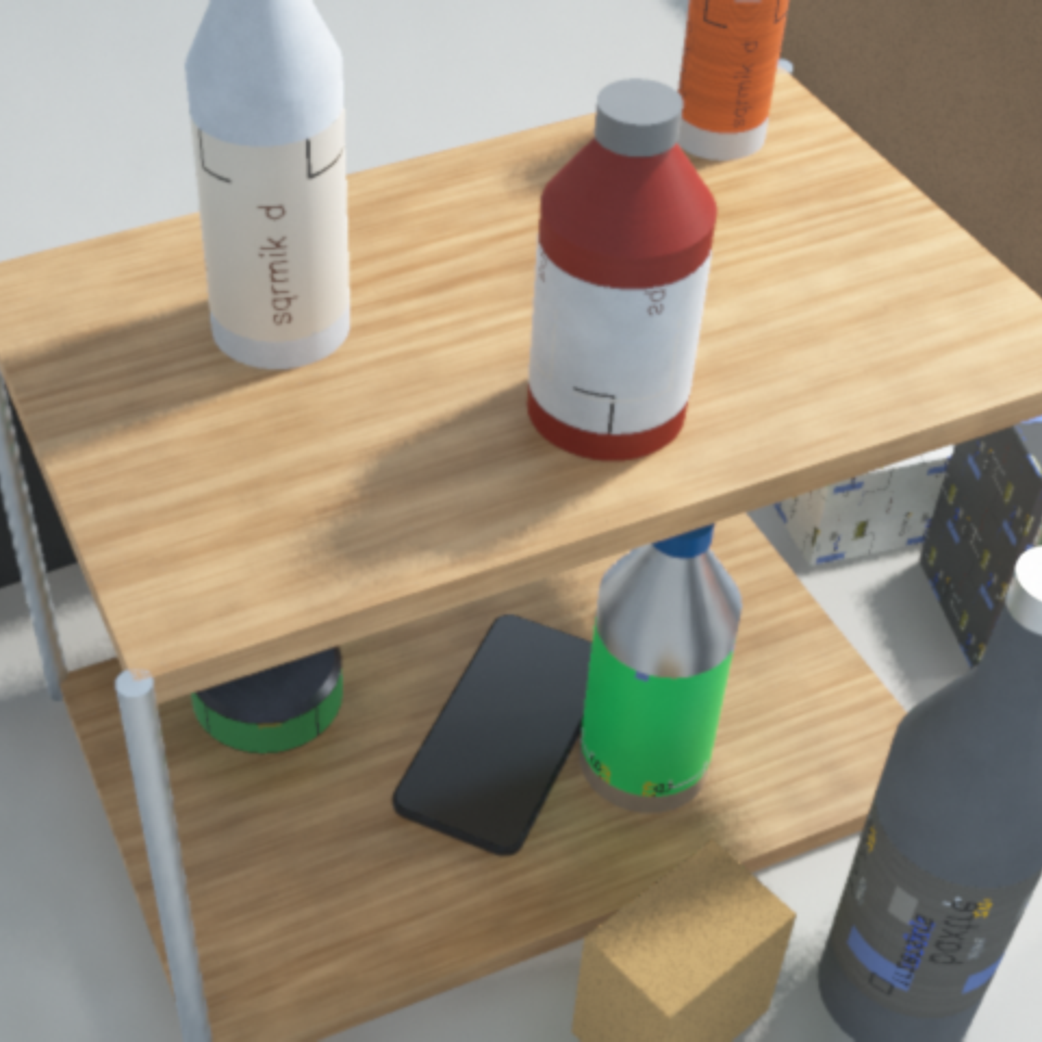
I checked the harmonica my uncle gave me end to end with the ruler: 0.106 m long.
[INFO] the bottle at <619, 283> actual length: 0.15 m
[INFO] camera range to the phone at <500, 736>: 0.938 m
